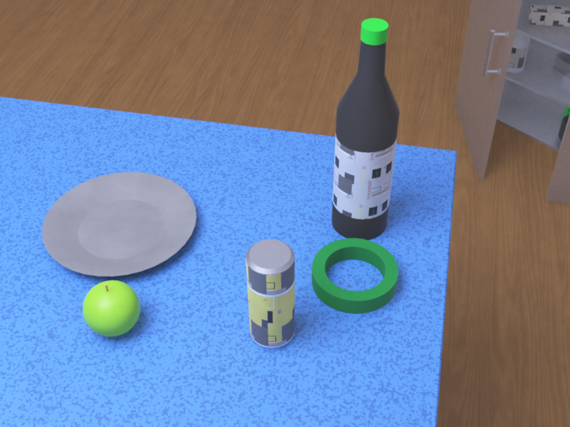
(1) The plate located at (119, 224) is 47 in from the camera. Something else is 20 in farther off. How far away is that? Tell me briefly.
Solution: It works out to 67 in.
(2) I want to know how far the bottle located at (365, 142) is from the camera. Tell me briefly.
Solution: The distance between the lens and the bottle located at (365, 142) is 41.1 in.
